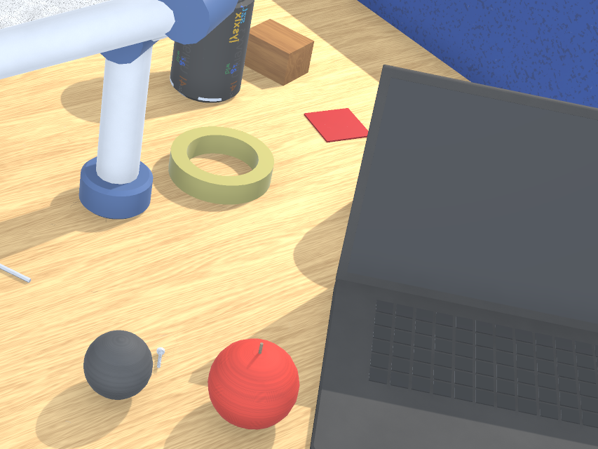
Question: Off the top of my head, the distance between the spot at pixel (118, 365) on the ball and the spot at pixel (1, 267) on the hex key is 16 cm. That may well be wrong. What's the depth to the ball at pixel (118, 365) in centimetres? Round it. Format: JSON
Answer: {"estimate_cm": 99}

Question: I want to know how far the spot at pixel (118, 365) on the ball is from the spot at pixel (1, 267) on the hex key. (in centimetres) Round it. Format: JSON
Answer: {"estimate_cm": 20}

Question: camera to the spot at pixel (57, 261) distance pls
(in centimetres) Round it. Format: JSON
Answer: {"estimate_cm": 115}

